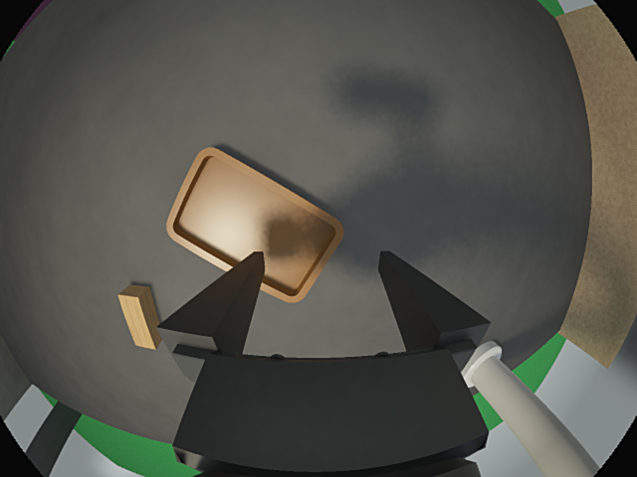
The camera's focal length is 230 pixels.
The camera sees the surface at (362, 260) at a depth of 8 inches.
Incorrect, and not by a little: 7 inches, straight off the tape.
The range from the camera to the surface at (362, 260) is 7 inches.
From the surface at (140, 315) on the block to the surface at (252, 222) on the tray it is 5 inches.
